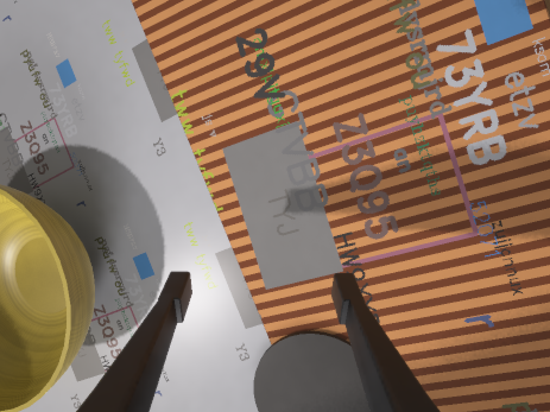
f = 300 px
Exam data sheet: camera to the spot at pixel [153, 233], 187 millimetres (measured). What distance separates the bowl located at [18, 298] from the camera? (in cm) Around 20.7 cm.
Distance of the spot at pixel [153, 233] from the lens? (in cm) 18.7 cm.
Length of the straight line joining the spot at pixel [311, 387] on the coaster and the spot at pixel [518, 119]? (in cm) Around 17.3 cm.
